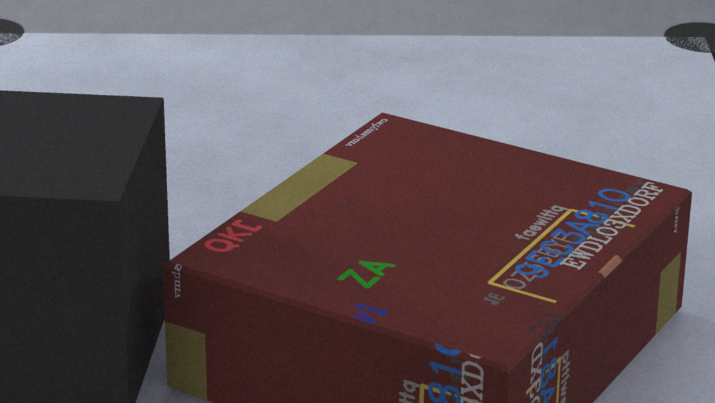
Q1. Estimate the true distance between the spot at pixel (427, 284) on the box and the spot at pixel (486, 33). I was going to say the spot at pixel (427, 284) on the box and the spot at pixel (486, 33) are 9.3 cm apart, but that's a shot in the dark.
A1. 303 cm

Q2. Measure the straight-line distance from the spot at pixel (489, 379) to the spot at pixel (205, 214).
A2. 12.5 cm

